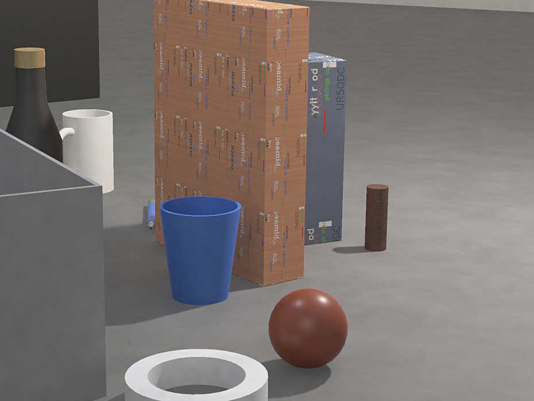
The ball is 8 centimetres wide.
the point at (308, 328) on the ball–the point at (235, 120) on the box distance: 38 centimetres
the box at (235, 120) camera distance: 148 centimetres
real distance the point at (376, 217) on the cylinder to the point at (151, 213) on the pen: 35 centimetres
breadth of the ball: 8 centimetres
